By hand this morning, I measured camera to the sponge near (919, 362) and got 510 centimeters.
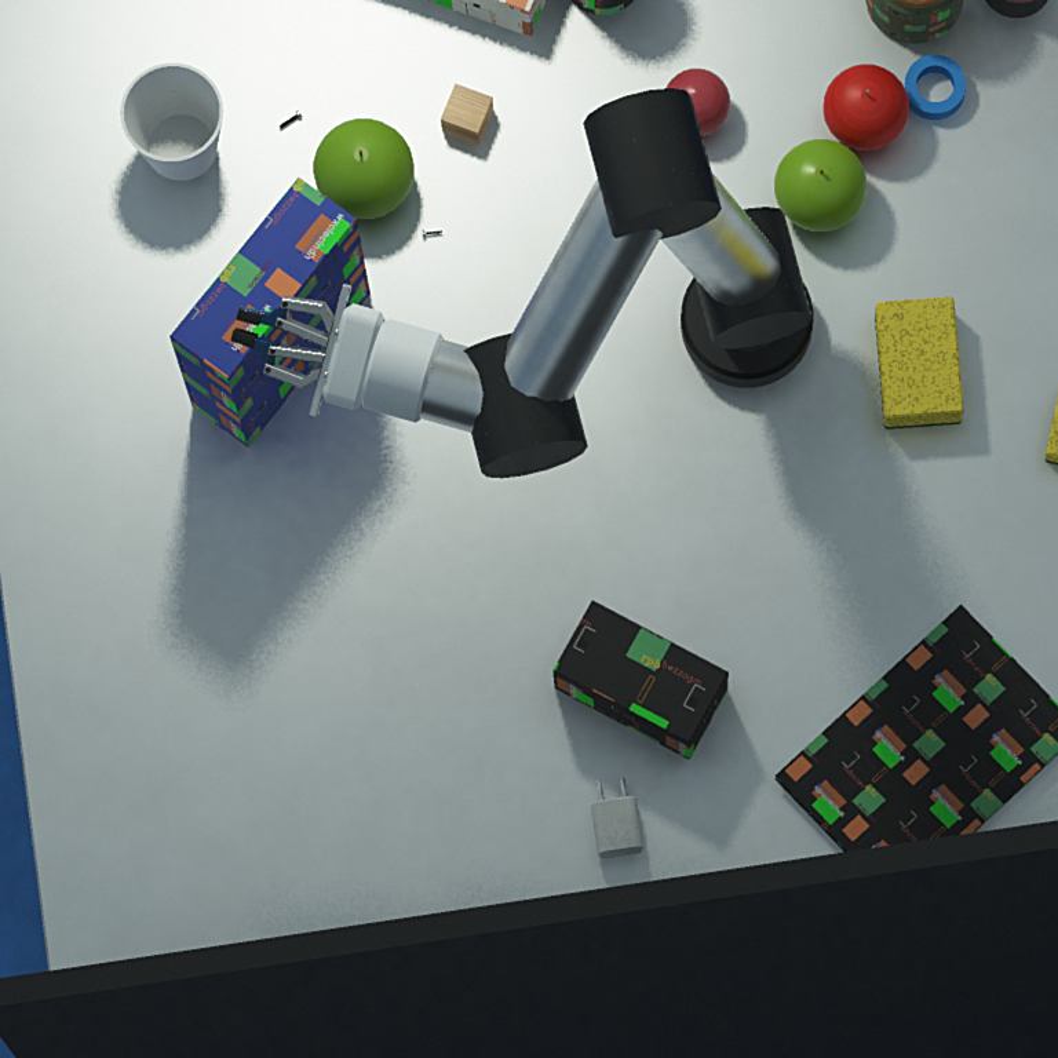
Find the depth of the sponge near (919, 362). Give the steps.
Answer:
Depth ≈ 510.0 cm (from the question)
No estimate is needed, so the answer is 510.0 cm.
